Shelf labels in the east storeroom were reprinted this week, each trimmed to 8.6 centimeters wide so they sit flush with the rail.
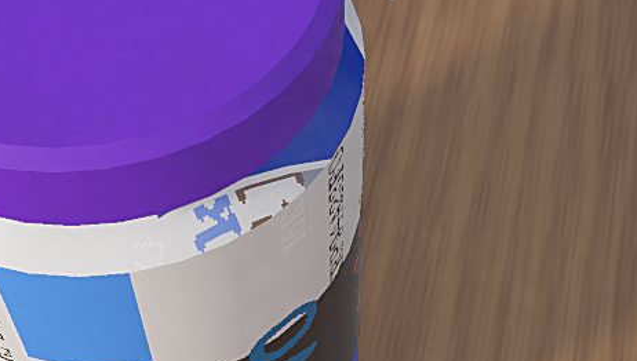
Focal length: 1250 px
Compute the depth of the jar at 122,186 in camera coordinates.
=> 14.8 centimeters
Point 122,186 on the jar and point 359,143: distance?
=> 4.5 centimeters
